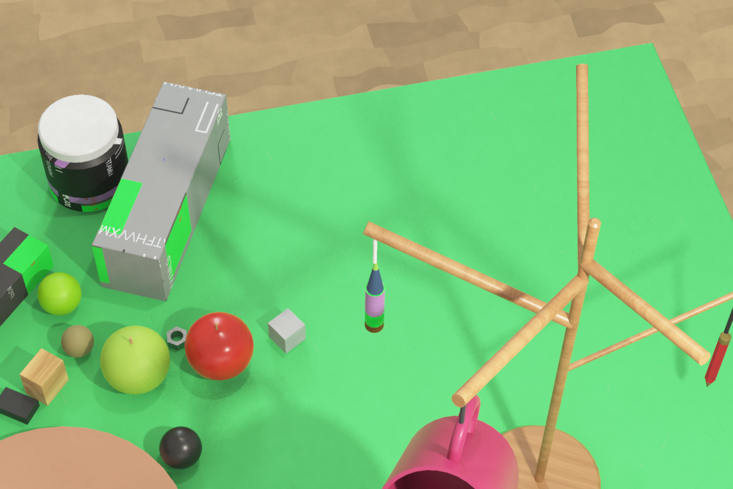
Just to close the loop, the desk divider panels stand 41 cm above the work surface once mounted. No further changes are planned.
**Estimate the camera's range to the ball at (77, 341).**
152 cm

